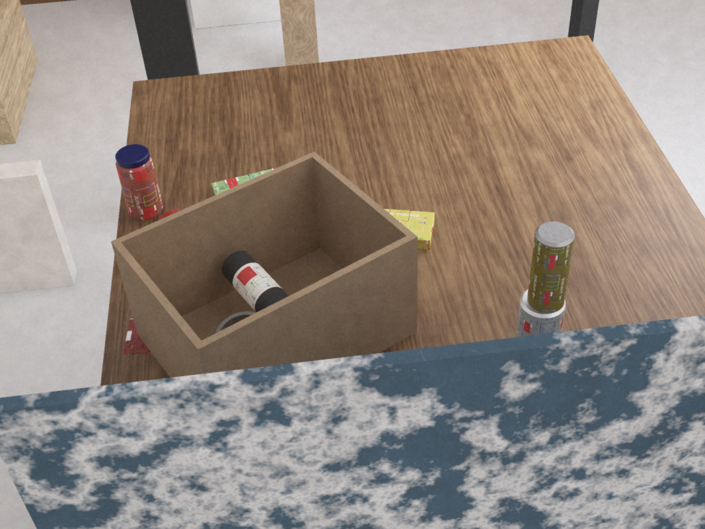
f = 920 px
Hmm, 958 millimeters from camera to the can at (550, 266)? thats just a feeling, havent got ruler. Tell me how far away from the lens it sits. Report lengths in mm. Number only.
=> 1264
